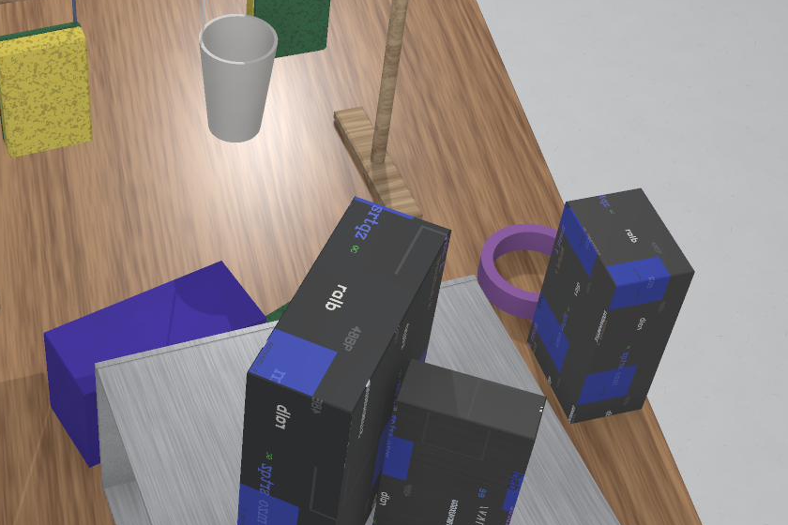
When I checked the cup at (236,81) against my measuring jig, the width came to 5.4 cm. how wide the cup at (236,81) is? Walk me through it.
True size ≈ 5.4 cm (your figure)
No estimate is needed, so the answer is 5.4 cm.
